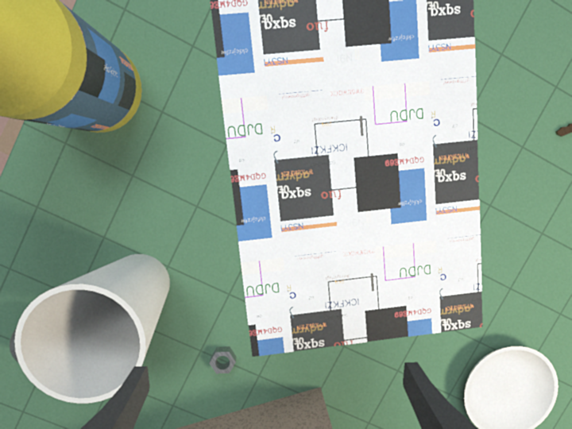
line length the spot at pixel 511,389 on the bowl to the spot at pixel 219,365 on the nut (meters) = 0.269
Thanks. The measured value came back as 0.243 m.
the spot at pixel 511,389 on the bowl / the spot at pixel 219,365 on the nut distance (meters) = 0.243
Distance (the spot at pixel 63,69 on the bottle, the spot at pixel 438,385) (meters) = 0.342
